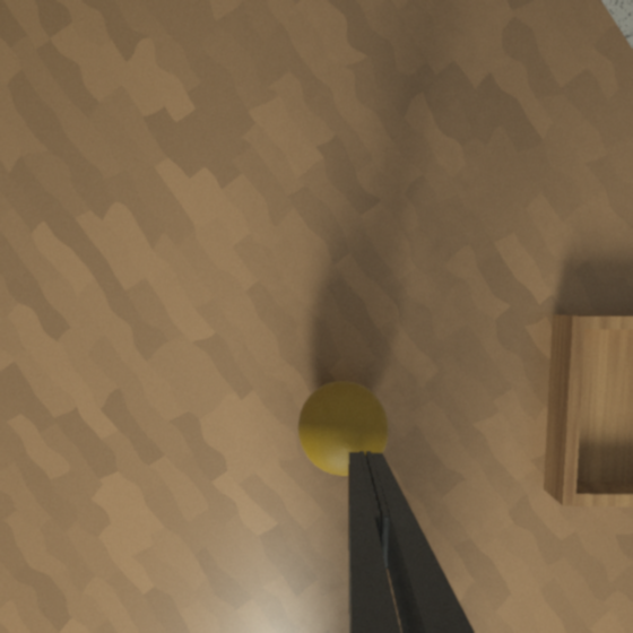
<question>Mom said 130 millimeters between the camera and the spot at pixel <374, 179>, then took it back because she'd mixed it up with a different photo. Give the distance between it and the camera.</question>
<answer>180 millimeters.</answer>
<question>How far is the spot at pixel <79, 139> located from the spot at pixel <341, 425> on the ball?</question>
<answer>194 millimeters.</answer>
